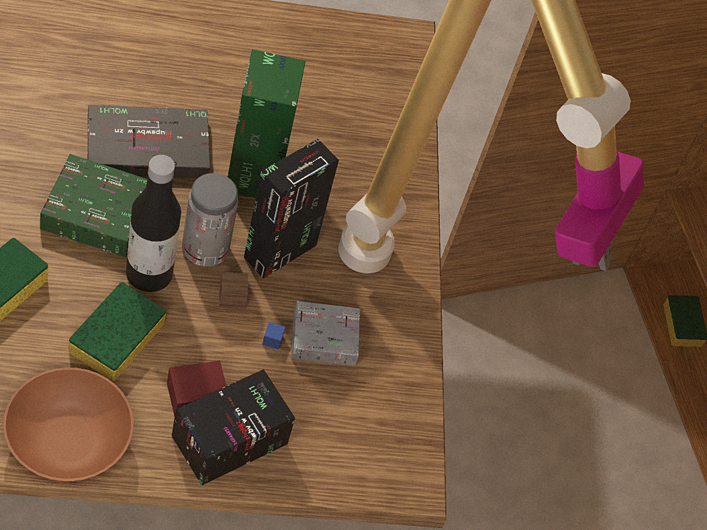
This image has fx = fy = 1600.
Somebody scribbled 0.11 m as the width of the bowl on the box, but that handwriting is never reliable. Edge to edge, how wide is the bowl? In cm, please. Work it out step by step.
Distance from the camera ≈ 189.0 cm
Opposite edges: (3, 424), (133, 424)
Size in pixels = 133 - 3 = 130 px
Actual size = distance from the camera * size in pixels / focal length = 189.0 * 130 / 1600 = 15.4 cm
